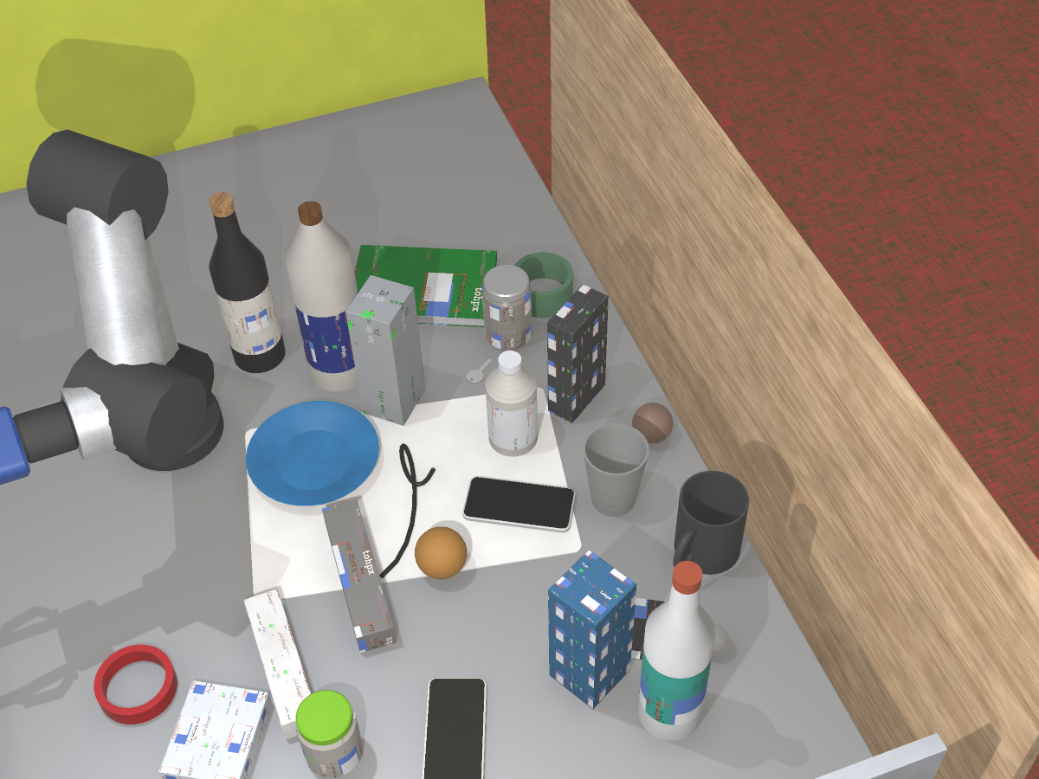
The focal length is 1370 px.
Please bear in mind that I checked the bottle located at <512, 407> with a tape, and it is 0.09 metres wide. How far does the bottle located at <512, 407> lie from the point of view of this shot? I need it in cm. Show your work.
Actual size ≈ 9.0 cm (your figure)
Edge pixels: (487, 404), (536, 402)
Size in the image = √((536 − 487)² + (404 − 402)²) = 49 px
Depth = focal length × actual size / size in the image = 1370 × 9.0 / 49 = 251.6 cm
